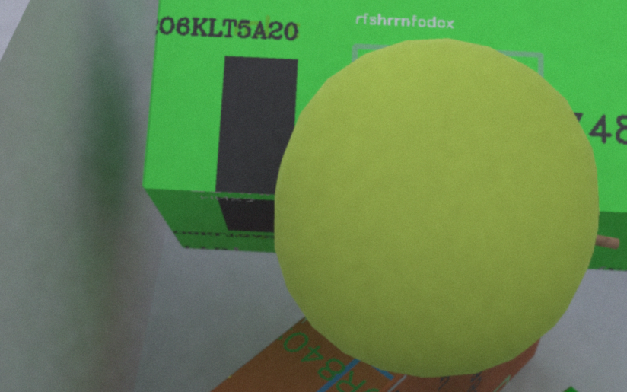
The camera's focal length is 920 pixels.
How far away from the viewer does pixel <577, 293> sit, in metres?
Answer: 0.447
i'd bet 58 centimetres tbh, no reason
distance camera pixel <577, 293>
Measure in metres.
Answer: 0.447
